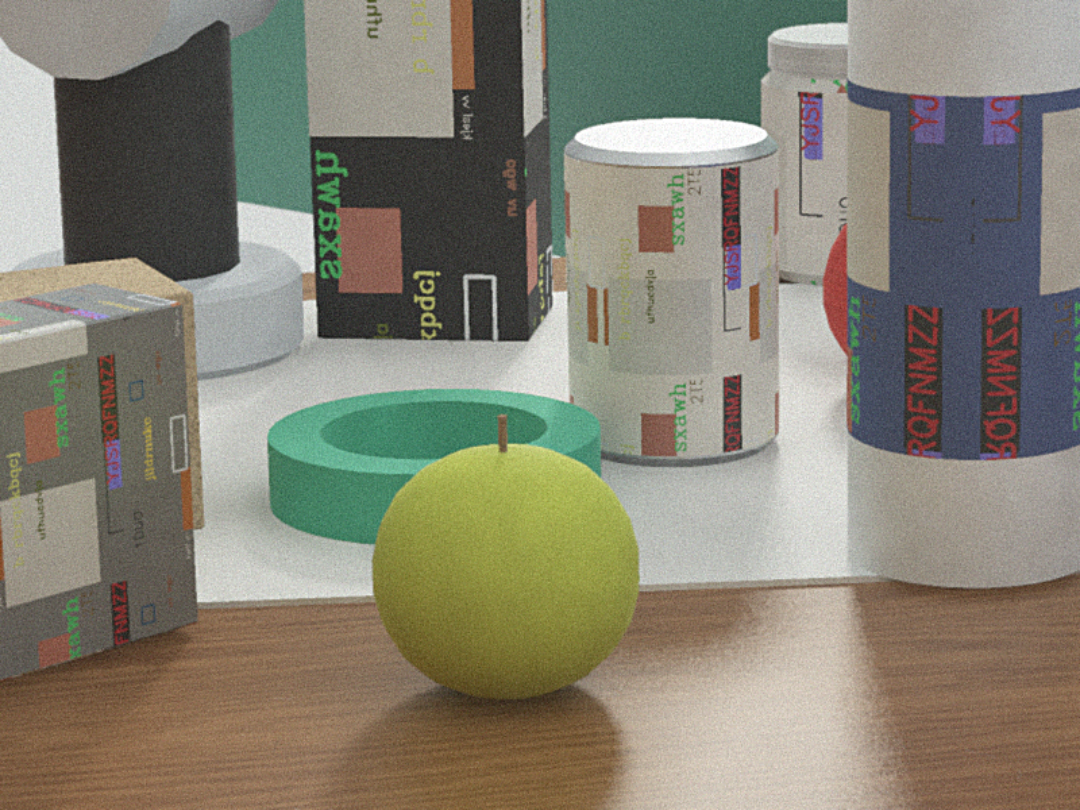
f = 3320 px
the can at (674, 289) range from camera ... 44 inches.
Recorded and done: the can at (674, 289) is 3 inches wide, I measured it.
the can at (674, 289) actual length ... 5 inches.
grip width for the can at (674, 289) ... 3 inches.
